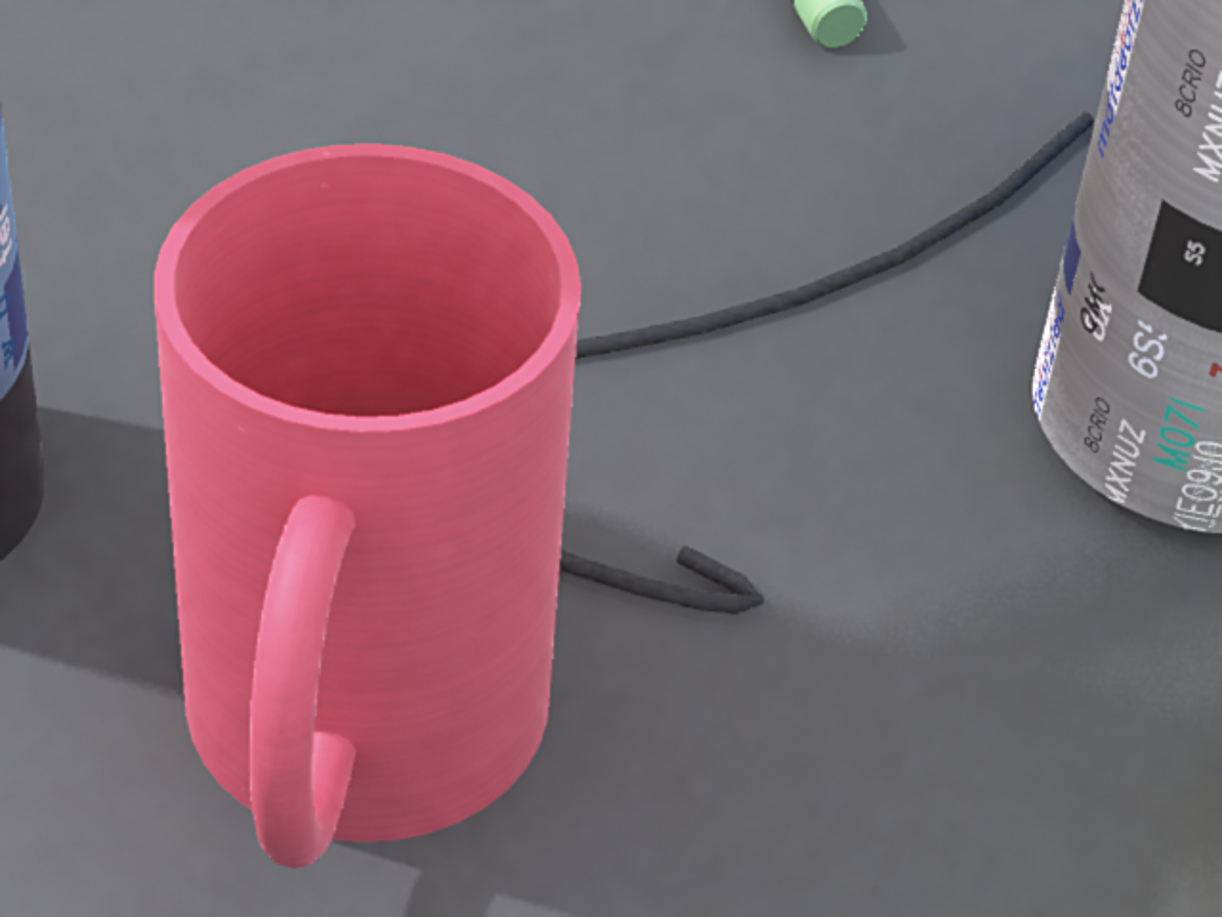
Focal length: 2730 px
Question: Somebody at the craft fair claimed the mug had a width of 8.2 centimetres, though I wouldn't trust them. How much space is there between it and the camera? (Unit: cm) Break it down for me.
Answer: Physical size ≈ 6.6 cm
Opposite edges: (173, 517), (563, 488)
Size in the image = sqrt((563 - 173)^2 + (517 - 488)^2) = 391 px
Depth = focal length * physical size / size in the image = 2730 * 6.6 / 391 = 46.1 cm
